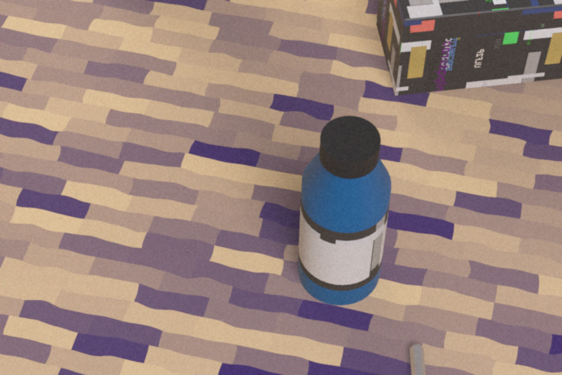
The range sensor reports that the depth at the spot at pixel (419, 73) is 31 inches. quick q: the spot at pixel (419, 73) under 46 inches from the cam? Yes.
